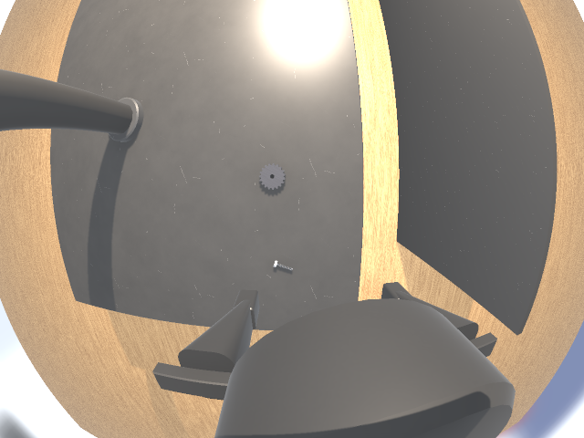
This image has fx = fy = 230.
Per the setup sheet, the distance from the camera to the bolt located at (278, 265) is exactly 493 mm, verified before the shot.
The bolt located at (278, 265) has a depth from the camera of 493 mm.
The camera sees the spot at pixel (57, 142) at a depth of 449 mm.
